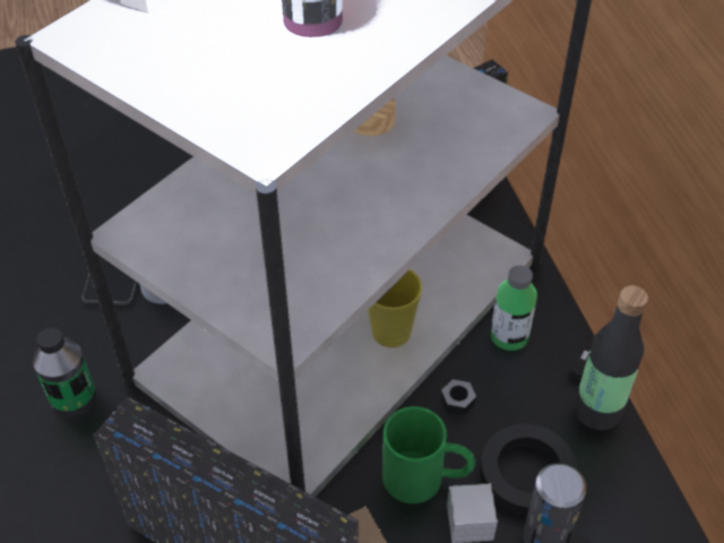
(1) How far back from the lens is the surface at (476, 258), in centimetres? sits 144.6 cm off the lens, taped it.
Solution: 144.6 cm
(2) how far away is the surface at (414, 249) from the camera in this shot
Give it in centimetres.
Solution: roughly 110.4 cm
